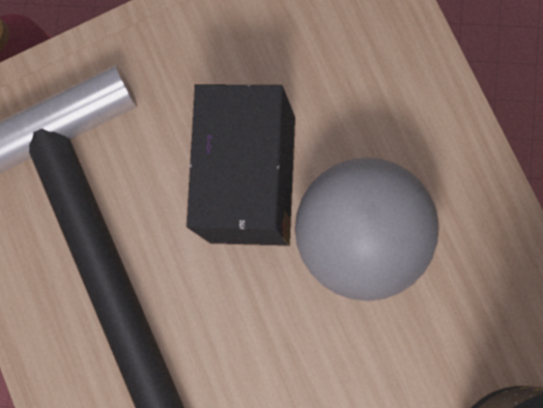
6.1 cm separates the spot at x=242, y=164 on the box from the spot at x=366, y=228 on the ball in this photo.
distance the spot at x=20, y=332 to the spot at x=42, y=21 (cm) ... 40
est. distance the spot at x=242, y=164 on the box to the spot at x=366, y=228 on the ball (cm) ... 6.1
